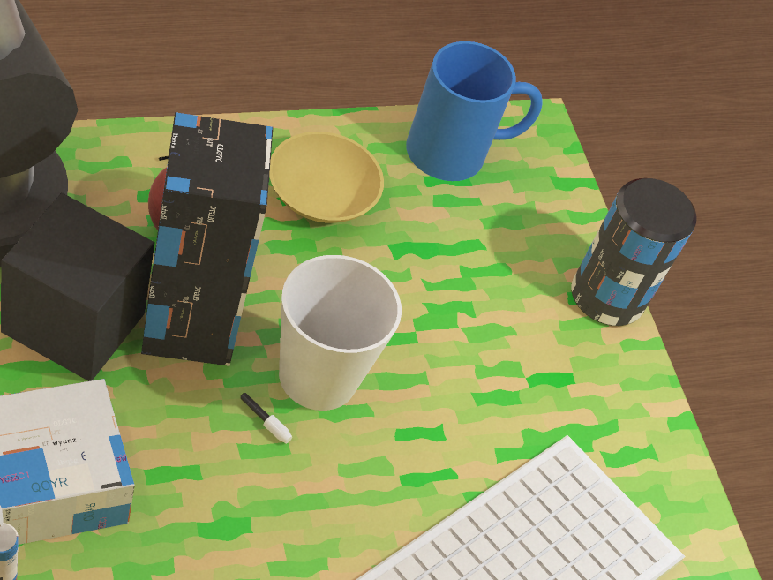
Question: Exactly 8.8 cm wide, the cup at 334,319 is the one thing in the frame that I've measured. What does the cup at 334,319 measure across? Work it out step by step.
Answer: True span = 8.8 cm, as given
No estimate is needed, so the answer is 8.8 cm.
